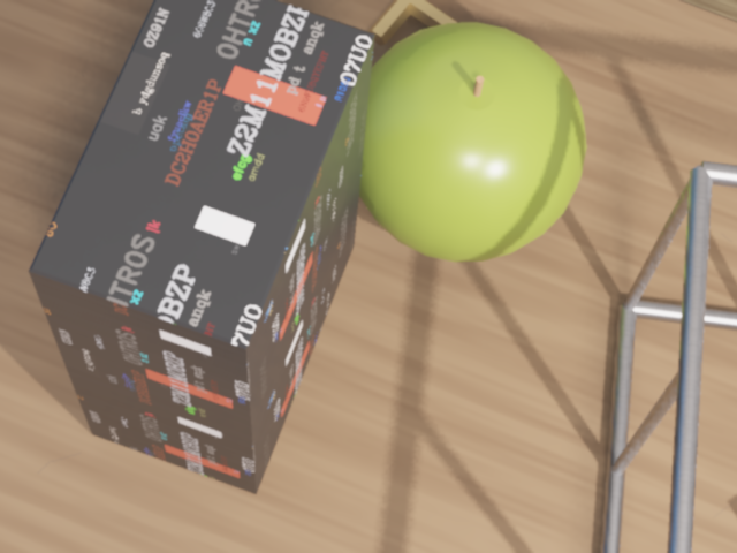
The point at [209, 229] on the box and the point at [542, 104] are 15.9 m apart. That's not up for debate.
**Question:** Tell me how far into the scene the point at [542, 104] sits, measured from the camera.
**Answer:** 57.9 cm

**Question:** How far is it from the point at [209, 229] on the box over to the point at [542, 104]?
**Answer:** It looks closer to 15.9 cm, so I'd double-check that 15.9 m.

